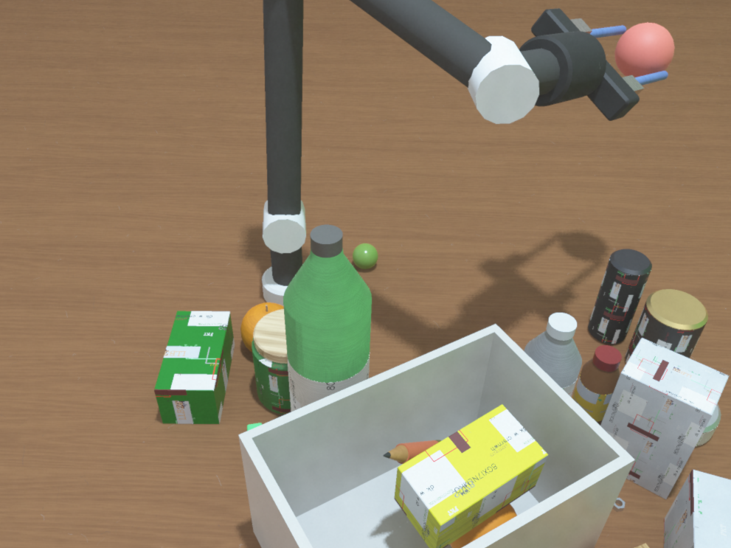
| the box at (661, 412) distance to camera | 73 centimetres. |
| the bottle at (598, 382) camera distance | 82 centimetres. |
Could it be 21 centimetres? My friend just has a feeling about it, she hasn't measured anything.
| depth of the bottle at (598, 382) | 82 centimetres. |
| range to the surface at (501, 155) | 137 centimetres. |
